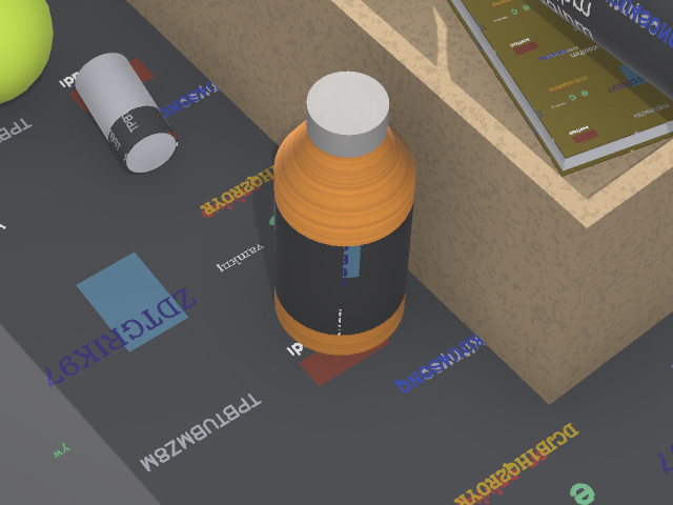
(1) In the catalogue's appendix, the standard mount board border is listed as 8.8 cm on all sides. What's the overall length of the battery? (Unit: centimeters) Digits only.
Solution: 5.6
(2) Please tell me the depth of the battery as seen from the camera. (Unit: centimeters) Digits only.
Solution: 84.5
